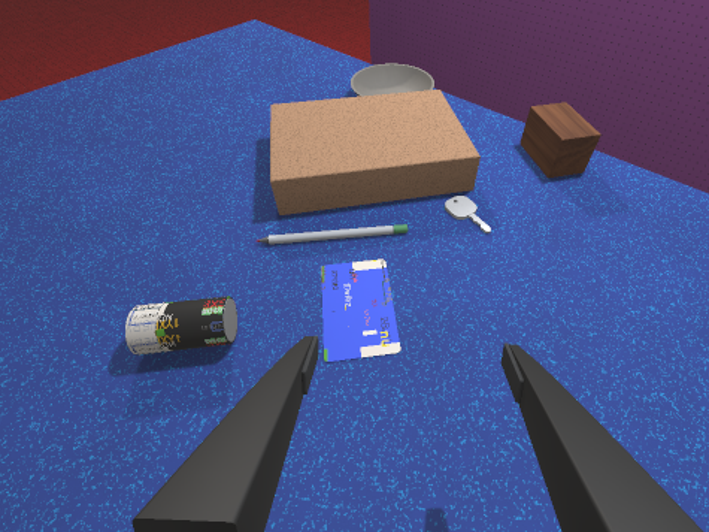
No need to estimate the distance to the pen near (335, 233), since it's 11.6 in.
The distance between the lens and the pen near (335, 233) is 11.6 in.
